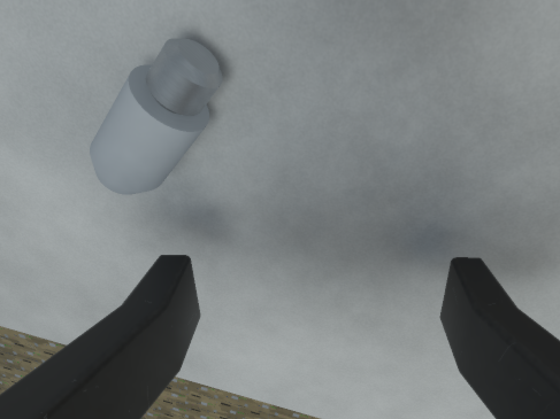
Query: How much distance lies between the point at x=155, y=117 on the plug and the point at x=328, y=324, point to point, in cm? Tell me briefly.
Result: approx 10 centimetres
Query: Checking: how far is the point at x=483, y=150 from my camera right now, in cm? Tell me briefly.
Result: The camera is 10.4 centimetres from the point at x=483, y=150.
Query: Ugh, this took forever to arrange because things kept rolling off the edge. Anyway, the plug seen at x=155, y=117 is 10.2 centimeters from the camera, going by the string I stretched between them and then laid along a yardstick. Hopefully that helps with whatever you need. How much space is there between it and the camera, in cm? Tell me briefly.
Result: Based on your figure, 10.2 centimetres.
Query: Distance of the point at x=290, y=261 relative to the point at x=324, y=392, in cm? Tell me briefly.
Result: Straight line: 8.2 centimetres.
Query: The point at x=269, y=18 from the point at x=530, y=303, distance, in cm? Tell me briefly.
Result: I get 11.5 centimetres.
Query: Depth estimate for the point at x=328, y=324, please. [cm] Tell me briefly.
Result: The camera is 16.1 centimetres from the point at x=328, y=324.
